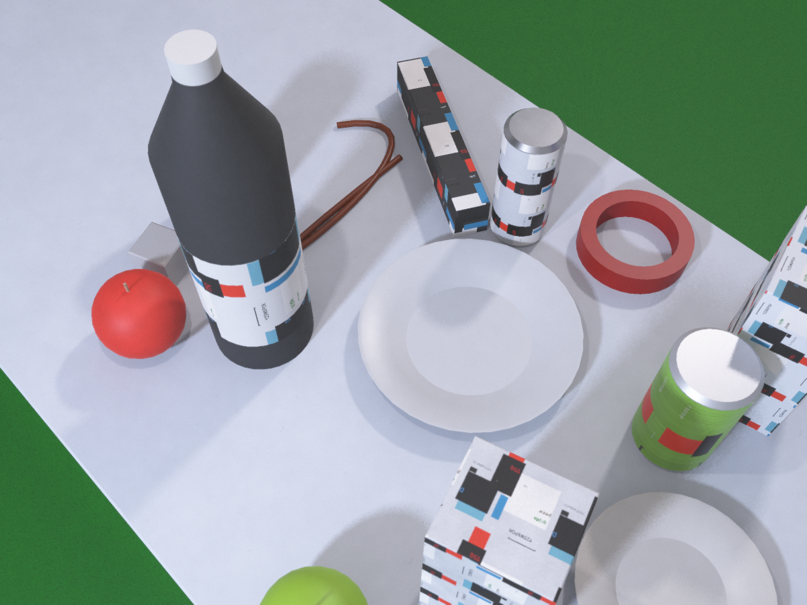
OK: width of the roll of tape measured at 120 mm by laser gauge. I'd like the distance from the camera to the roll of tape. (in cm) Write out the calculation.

Real span = 12.0 cm (your figure)
Opposite edges: (580, 223), (689, 260)
Span in pixels = √((689 - 580)² + (260 - 223)²) = 115 px
Focal length ≈ 830 px
Depth = focal length × real span / span in pixels = 830 × 12.0 / 115 = 86.6 cm
